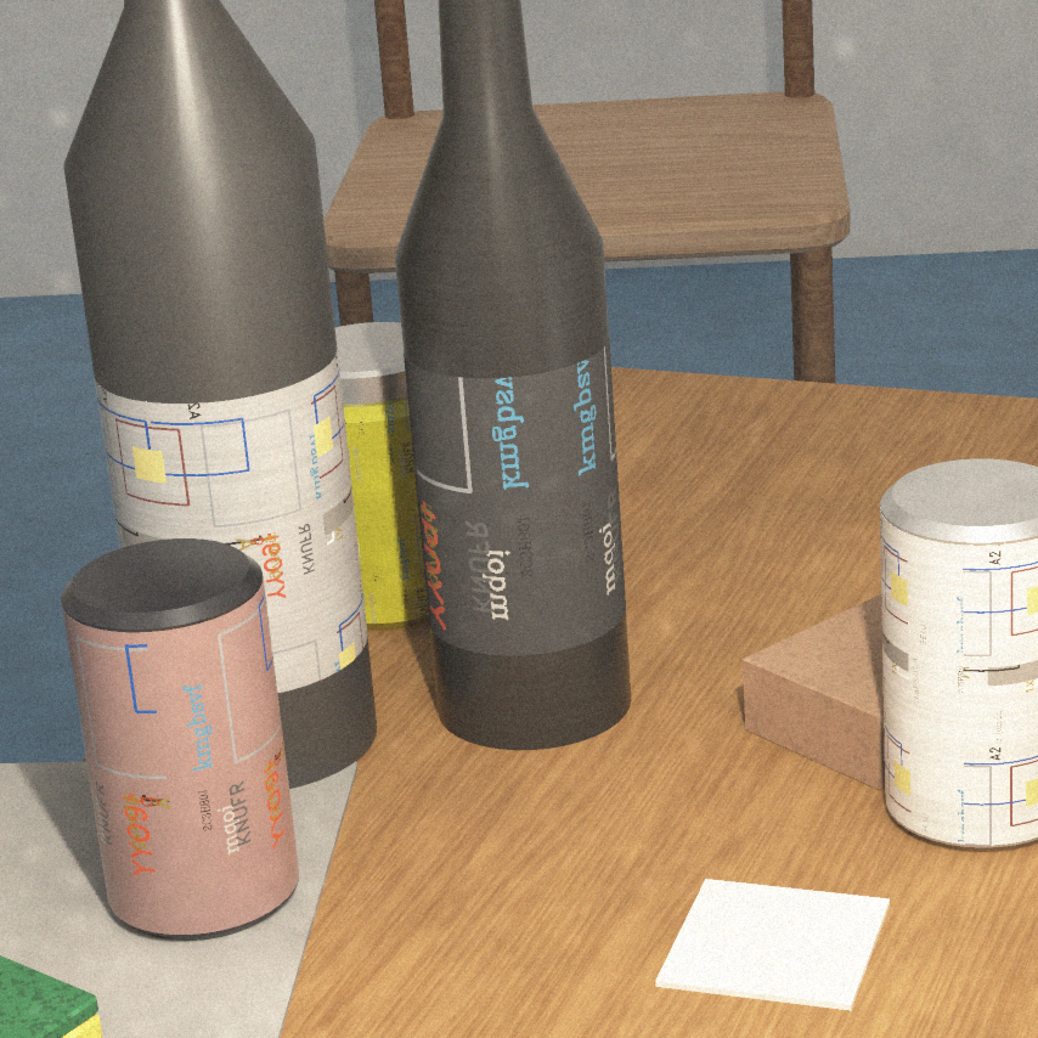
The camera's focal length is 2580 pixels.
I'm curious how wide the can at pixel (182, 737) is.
roughly 2.5 inches
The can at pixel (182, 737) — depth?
32.8 inches, roughly.
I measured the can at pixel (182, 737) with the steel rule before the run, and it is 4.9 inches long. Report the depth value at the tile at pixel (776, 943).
30.9 inches.
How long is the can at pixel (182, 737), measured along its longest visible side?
4.9 inches, as you mentioned.
